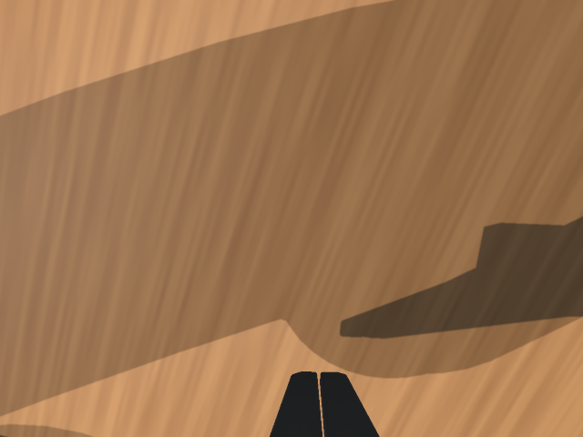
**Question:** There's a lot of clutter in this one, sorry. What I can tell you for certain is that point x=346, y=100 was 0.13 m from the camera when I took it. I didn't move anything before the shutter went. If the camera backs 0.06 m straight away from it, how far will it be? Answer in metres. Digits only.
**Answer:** 0.19

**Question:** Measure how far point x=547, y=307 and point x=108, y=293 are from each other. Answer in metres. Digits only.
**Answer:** 0.13

